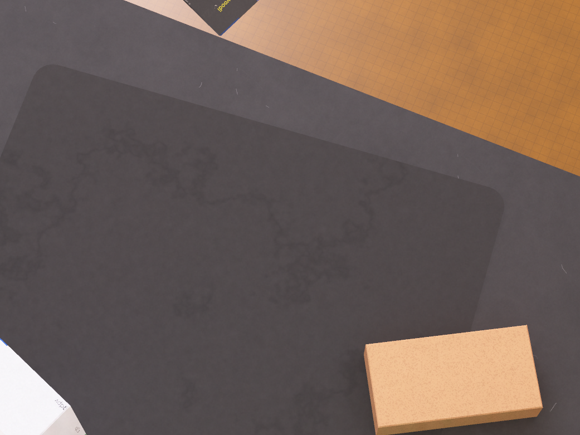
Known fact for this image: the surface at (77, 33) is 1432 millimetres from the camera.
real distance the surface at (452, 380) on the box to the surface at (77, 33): 489 millimetres
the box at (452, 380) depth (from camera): 1276 millimetres
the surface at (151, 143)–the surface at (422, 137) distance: 252 millimetres
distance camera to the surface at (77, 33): 1432 millimetres
